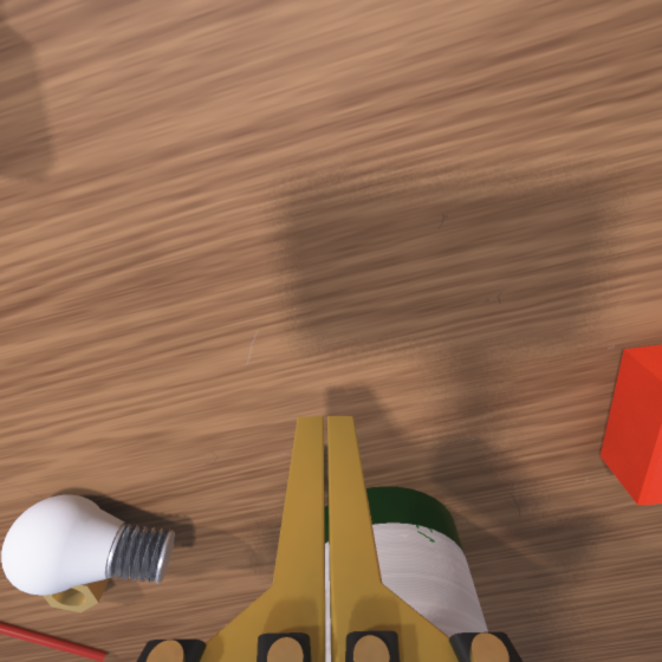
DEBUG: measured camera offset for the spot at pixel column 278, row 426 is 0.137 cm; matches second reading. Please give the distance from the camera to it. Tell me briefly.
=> It looks closer to 0.137 metres, so I'd double-check that 0.137 cm.
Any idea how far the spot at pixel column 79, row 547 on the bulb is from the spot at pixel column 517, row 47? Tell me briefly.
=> ~0.178 metres
